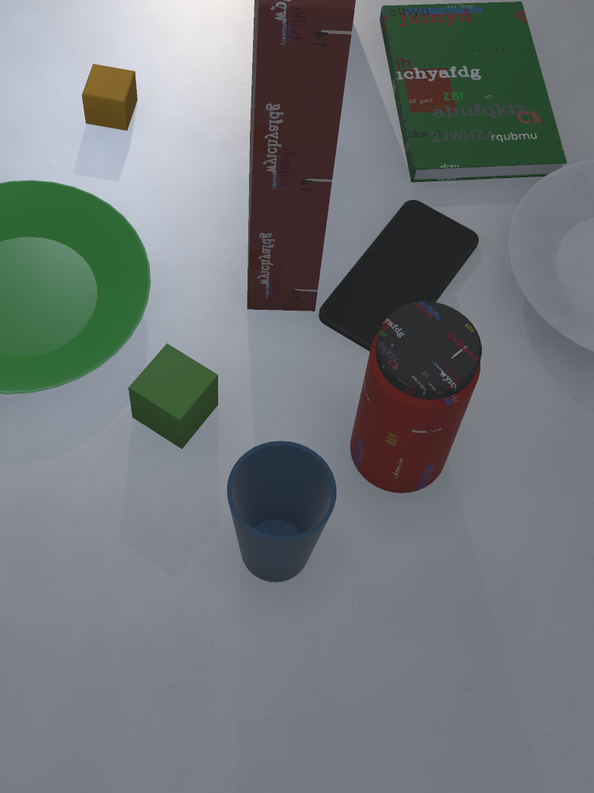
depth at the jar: 0.708 m
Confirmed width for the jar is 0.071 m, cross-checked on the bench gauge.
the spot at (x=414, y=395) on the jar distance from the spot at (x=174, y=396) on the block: 0.194 m
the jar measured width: 0.071 m
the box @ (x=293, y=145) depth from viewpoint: 0.763 m
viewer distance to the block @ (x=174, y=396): 0.839 m
